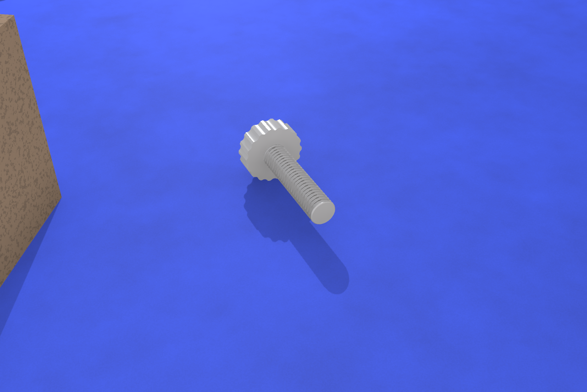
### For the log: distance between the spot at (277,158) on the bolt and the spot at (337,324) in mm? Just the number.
118

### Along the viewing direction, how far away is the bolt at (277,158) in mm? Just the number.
430

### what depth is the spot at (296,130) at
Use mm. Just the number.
502

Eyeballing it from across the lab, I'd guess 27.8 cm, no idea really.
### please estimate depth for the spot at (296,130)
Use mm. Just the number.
502

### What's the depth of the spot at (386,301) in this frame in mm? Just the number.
370

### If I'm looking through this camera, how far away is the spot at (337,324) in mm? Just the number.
357

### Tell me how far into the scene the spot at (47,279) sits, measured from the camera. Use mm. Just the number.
384

